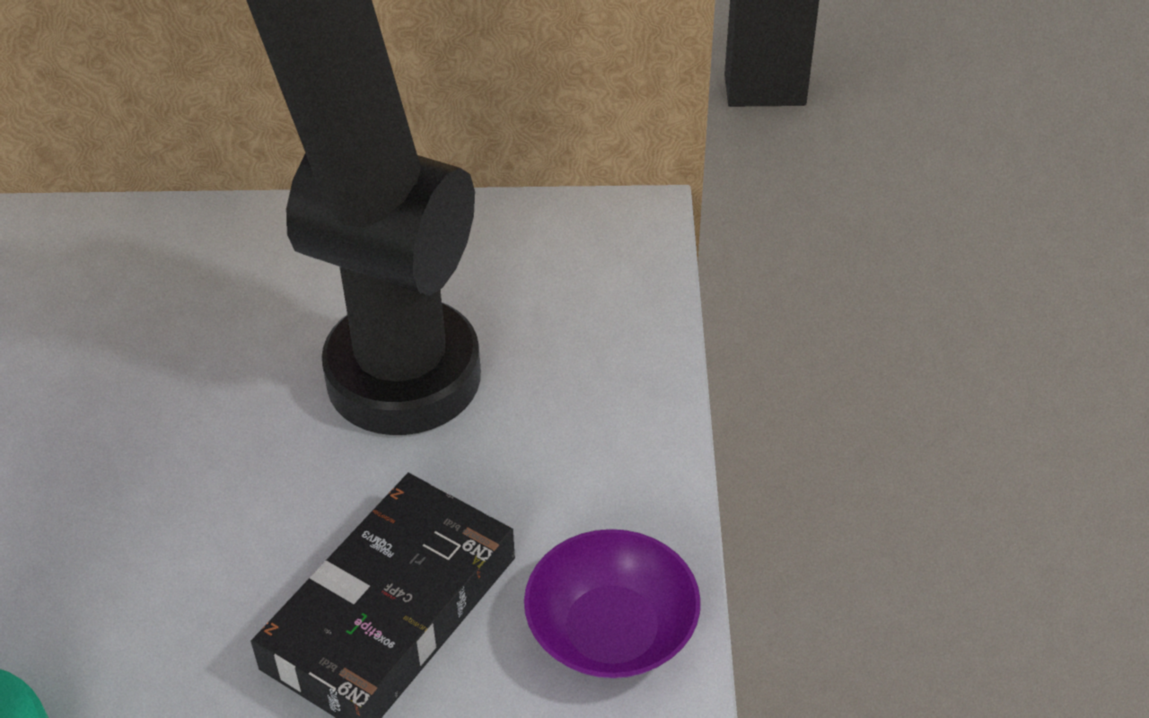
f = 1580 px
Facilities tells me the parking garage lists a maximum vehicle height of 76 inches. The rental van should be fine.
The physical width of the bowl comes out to 4 inches.
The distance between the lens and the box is 39 inches.
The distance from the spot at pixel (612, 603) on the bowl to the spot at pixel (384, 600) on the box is 6 inches.
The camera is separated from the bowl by 40 inches.
